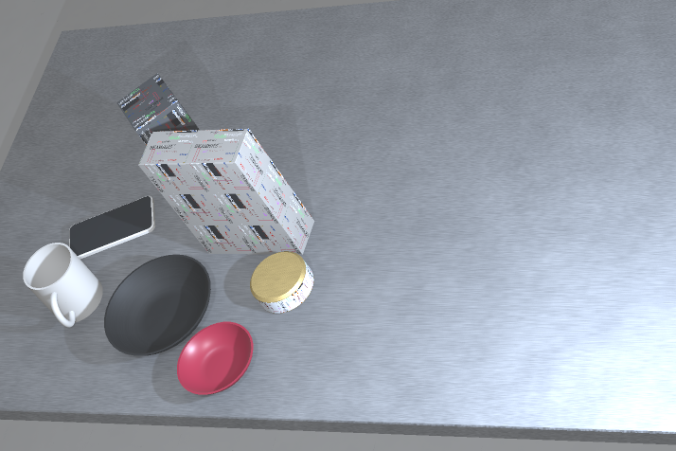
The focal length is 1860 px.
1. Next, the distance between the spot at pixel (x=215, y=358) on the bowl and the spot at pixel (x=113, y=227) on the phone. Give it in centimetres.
34 centimeters.
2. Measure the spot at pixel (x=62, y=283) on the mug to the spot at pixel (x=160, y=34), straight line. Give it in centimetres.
55 centimeters.
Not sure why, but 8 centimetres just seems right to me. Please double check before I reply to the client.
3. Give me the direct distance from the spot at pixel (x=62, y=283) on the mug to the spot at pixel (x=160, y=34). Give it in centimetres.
55 centimeters.
